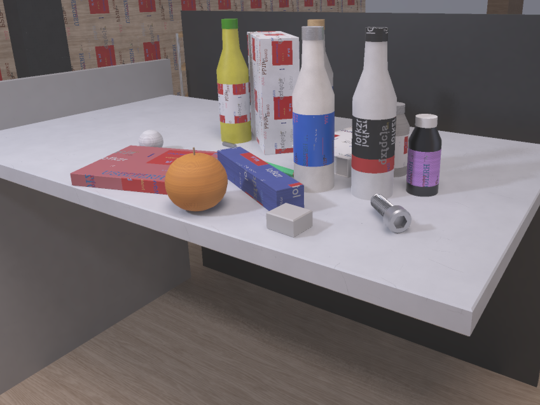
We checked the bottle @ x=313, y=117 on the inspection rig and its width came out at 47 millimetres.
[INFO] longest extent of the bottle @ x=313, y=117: 189 millimetres.
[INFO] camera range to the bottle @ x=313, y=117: 566 millimetres.
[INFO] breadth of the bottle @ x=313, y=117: 47 millimetres.
